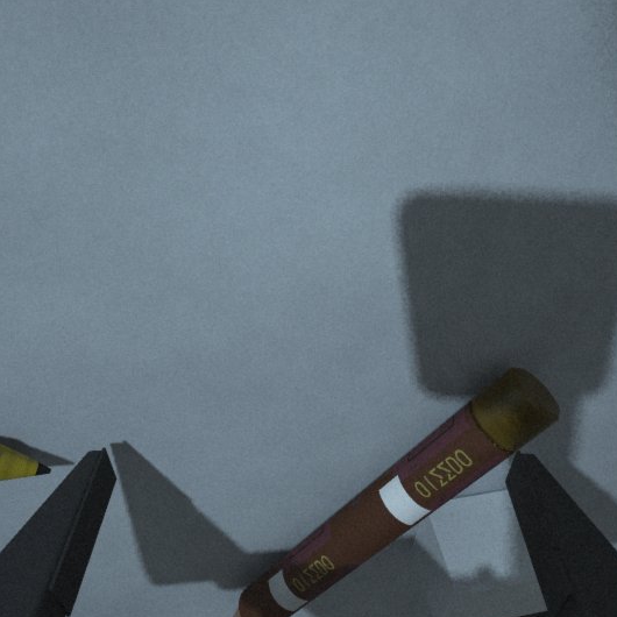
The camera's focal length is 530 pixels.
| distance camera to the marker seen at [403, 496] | 13.7 centimetres |
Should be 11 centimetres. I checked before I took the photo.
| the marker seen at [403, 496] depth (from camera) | 11 centimetres |
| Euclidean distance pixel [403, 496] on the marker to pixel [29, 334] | 7.7 centimetres |
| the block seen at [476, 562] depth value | 12.2 centimetres |
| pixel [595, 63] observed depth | 6.5 centimetres |
